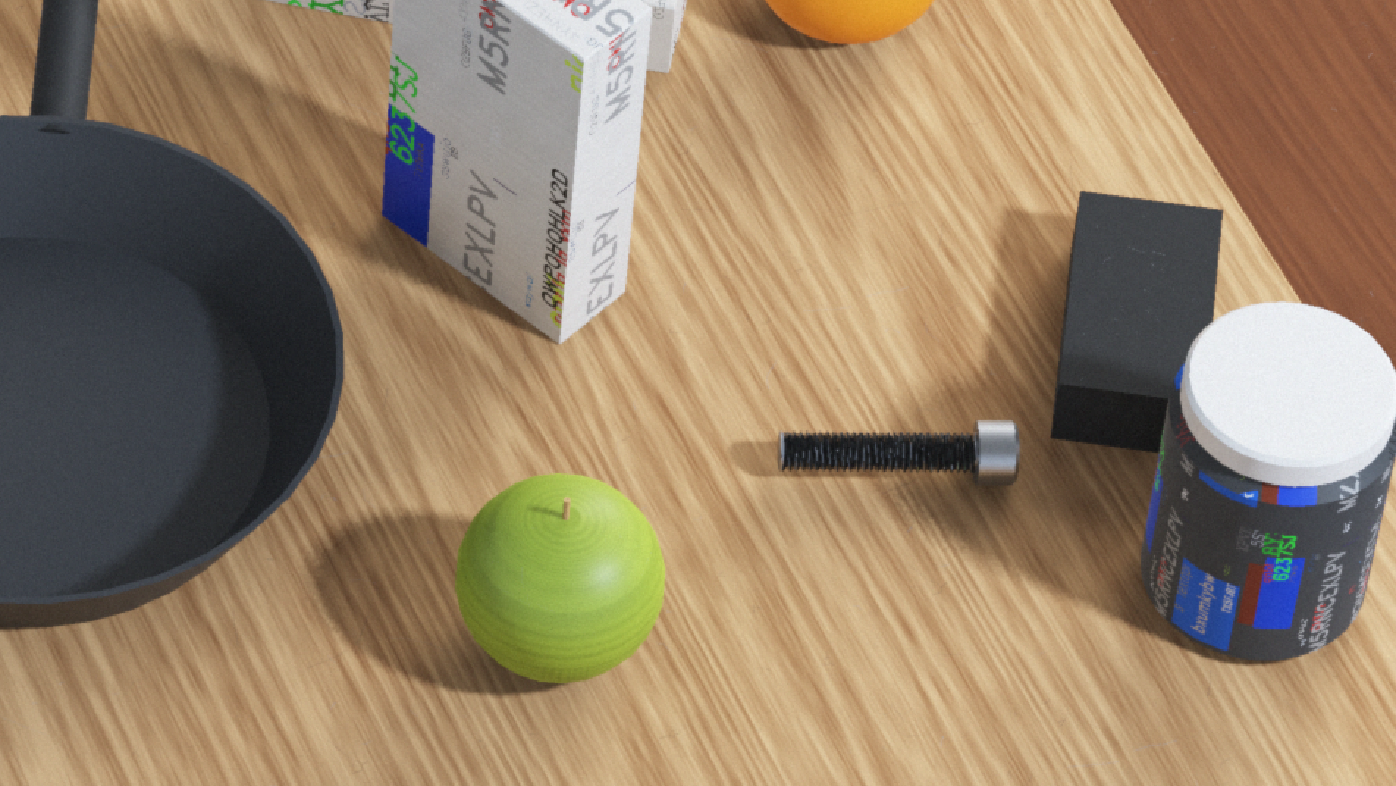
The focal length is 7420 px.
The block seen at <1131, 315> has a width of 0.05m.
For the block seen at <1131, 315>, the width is 0.05m.
